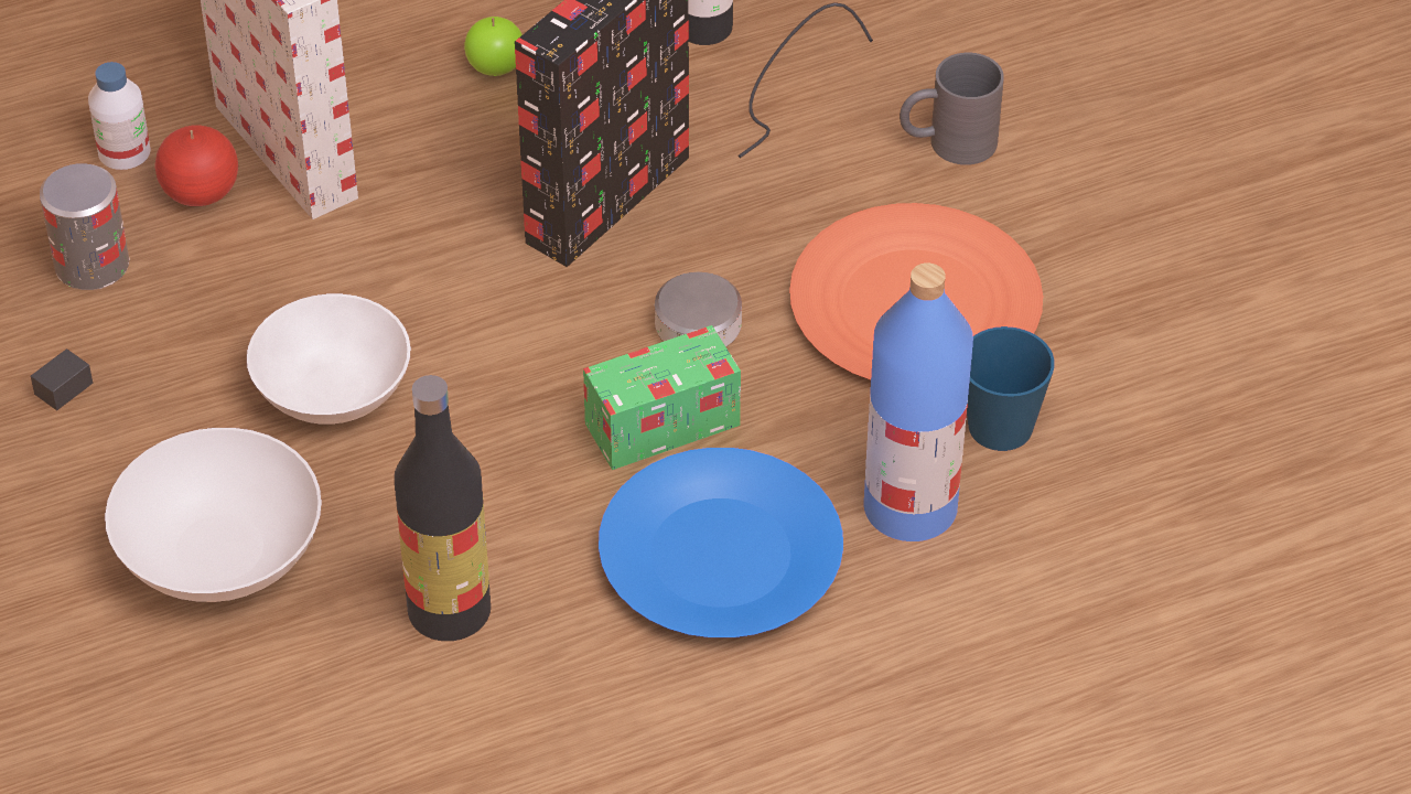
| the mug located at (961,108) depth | 3.36 metres |
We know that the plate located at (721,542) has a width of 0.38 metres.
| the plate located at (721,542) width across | 0.38 metres |
